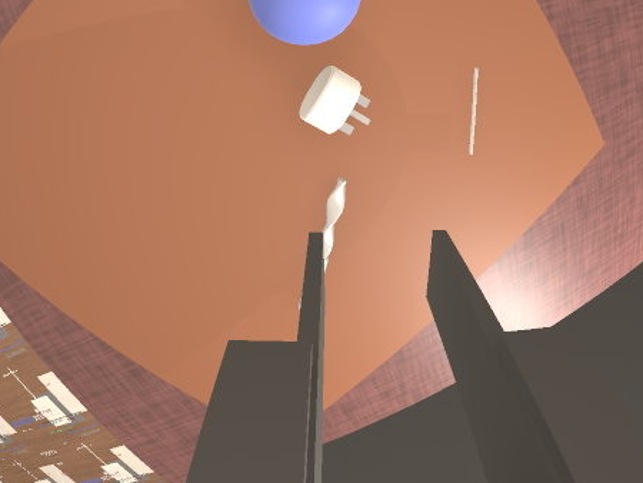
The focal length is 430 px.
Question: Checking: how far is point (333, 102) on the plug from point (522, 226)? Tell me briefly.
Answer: It's about 0.23 metres.

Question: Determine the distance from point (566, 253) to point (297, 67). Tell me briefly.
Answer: Roughly 0.34 metres in a straight line.

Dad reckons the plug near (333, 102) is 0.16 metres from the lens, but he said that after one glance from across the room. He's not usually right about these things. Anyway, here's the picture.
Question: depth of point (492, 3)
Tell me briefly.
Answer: Its depth is about 0.27 metres.

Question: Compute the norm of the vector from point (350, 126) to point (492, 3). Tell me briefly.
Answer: I'd say 0.15 metres.

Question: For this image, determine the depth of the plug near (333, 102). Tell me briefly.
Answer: 0.25 metres, roughly.

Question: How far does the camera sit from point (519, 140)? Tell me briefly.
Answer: Depth: 0.33 metres.

